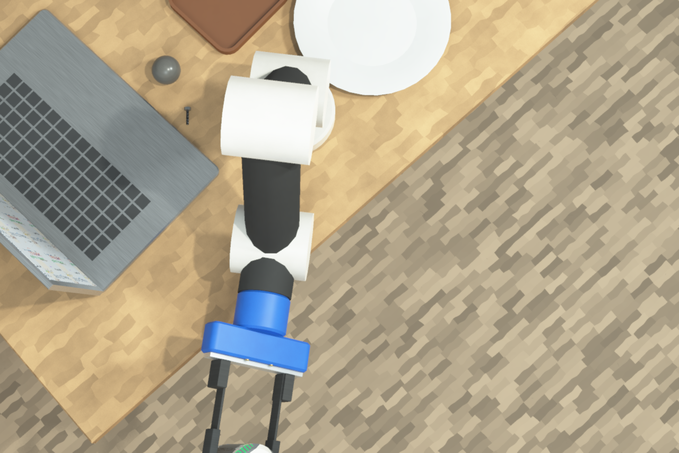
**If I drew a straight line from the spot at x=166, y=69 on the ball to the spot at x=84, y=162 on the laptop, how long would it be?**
My estimate is 0.5 ft.

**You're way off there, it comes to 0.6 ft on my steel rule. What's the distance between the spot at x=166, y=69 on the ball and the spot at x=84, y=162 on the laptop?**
0.6 ft

